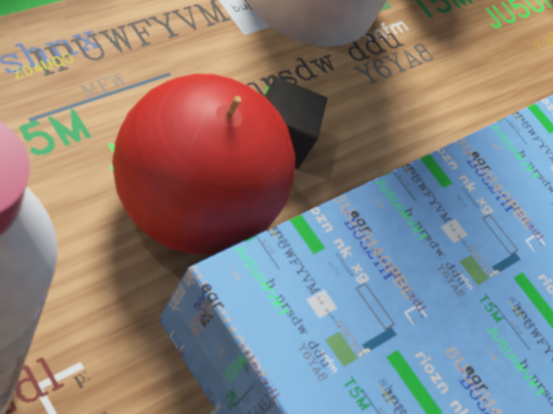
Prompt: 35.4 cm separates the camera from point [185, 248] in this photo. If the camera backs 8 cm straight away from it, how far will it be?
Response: That would be 43.4 cm.

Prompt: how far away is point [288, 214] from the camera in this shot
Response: 40.9 cm from the camera.

